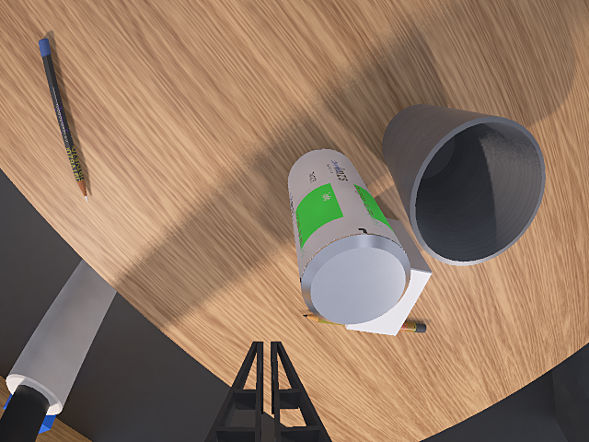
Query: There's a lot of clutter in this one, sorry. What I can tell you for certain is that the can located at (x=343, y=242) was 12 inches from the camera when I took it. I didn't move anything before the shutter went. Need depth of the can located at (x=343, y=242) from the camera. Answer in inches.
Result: 12
